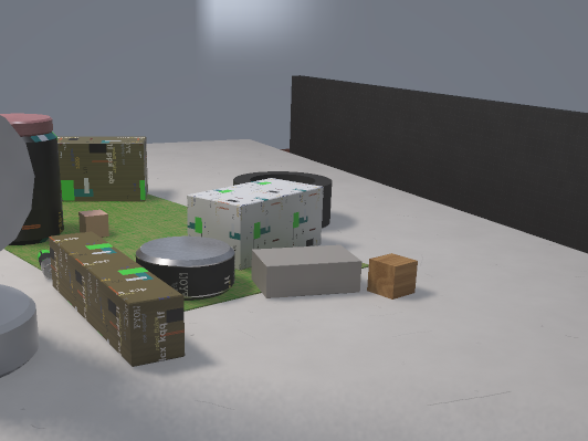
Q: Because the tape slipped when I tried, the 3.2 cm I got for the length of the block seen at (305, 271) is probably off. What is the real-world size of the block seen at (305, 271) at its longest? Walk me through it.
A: Depth ~ 66.0 cm
Opposite edges: (252, 274), (360, 268)
Span in the image = sqrt((360 - 252)**2 + (274 - 268)**2) = 108 px
Focal length ~ 770 px
Real span = depth * span in the image / focal length = 66.0 * 108 / 770 = 9.3 cm
